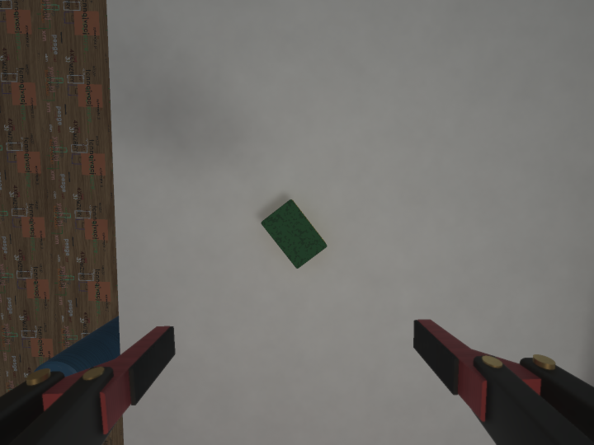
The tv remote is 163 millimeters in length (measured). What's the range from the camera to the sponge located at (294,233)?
Roughly 354 millimeters.
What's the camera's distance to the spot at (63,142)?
The camera is 1269 millimeters from the spot at (63,142).
